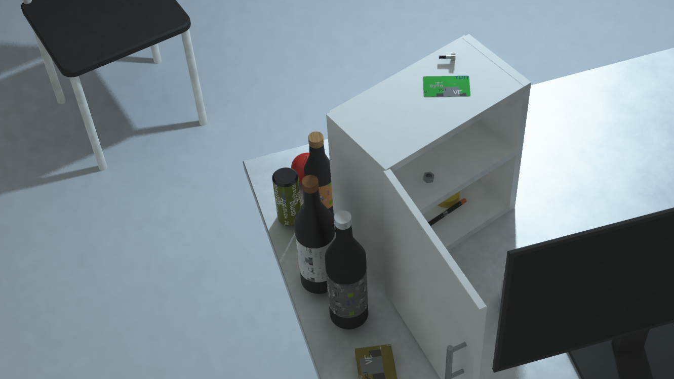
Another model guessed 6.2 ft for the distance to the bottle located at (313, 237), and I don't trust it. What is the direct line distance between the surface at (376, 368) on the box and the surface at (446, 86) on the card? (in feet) 1.8 ft.
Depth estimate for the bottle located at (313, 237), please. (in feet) 6.5 ft.
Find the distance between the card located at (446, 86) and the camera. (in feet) 6.4 ft.
